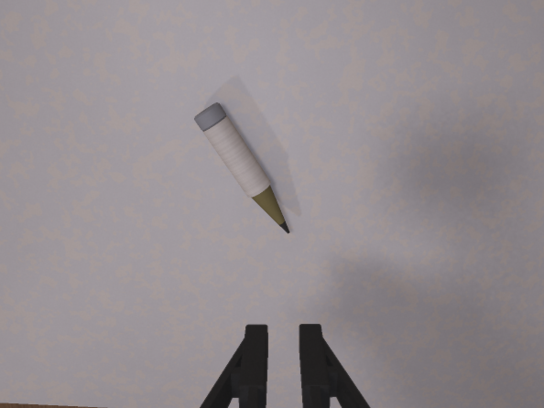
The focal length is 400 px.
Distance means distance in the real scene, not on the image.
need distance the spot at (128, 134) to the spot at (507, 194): around 9.6 inches
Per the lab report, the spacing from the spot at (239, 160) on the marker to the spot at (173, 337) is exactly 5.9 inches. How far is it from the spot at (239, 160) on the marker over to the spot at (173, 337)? 5.9 inches
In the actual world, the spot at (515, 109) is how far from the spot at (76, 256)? around 11.6 inches
